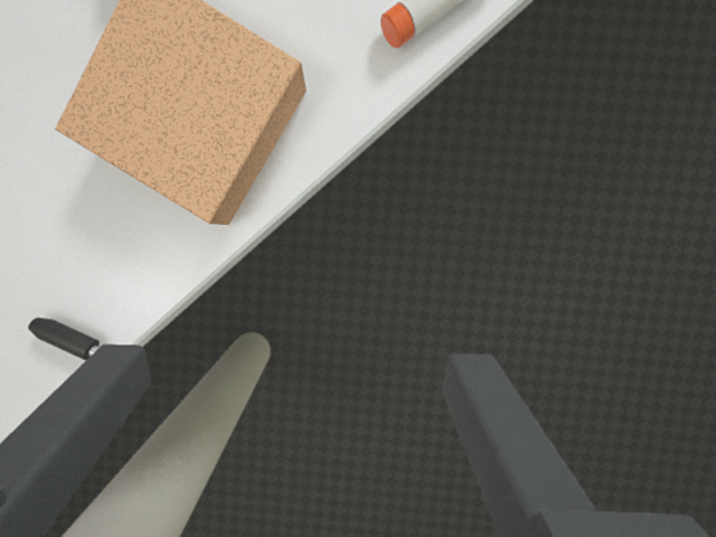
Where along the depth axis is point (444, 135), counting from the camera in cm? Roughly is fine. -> 84 cm.
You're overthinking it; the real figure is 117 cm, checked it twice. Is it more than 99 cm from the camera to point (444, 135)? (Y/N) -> Y.
